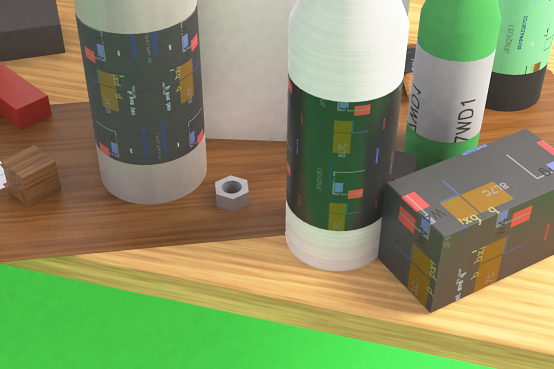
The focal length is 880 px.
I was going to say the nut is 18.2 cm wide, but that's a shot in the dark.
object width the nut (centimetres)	2.6
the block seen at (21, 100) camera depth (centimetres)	77.2
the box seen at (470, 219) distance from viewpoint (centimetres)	57.7
